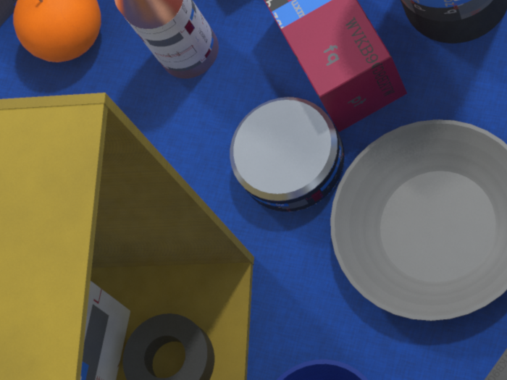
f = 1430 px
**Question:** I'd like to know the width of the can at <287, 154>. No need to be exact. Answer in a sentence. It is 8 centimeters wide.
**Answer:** For the can at <287, 154>, the width is 8 centimeters.

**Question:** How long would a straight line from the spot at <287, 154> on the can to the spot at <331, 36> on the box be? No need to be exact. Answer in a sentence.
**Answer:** A string stretched from the spot at <287, 154> on the can to the spot at <331, 36> on the box would measure 9 centimeters.

